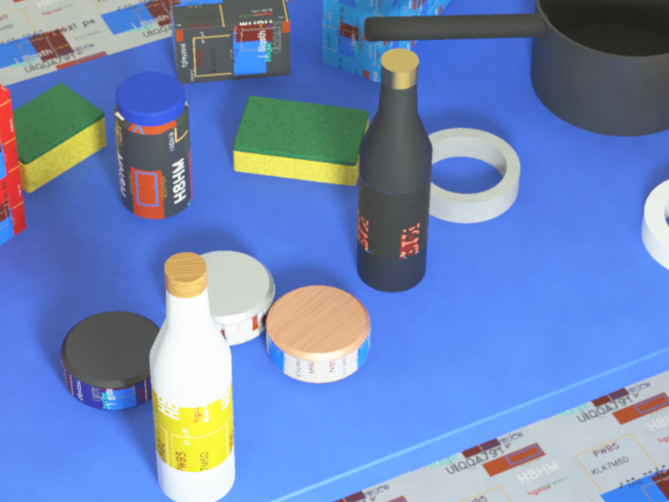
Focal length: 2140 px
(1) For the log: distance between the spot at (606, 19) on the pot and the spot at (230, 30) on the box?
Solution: Just about 38 cm.
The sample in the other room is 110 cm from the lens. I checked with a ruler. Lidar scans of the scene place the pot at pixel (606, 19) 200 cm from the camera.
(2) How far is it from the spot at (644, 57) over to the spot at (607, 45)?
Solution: 15 cm
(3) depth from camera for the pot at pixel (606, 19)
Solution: That's 200 cm.
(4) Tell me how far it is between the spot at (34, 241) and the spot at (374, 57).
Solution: I get 36 cm.
